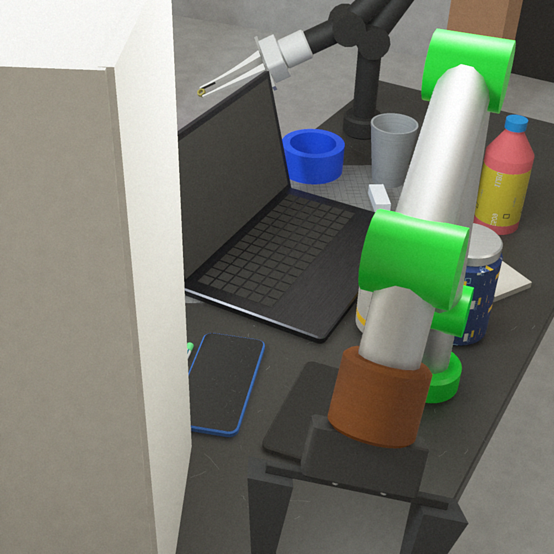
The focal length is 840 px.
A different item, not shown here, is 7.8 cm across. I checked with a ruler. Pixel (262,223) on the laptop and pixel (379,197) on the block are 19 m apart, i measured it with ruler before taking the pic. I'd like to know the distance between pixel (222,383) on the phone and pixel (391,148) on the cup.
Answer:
52.4 cm
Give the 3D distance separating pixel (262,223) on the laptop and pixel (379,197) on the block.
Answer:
It looks closer to 19.3 cm, so I'd double-check that 19 m.
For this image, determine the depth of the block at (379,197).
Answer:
129.5 cm
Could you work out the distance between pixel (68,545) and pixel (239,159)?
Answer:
65.6 cm
